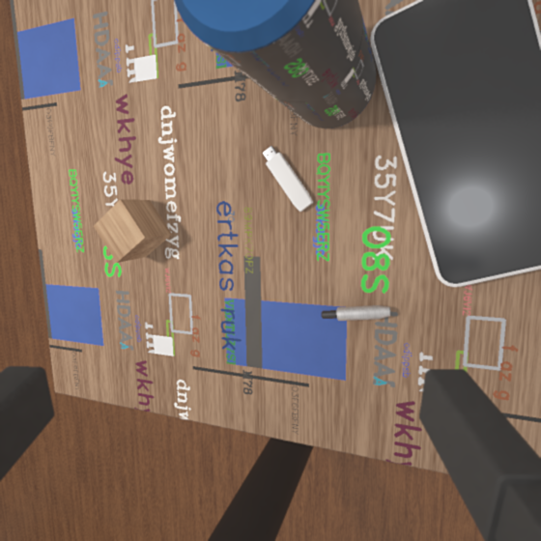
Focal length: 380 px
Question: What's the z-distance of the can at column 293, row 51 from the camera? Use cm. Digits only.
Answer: 12.2

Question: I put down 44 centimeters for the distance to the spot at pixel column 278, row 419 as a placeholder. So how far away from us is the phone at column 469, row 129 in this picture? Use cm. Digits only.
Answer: 20.3

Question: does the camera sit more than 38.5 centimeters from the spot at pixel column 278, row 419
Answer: No.

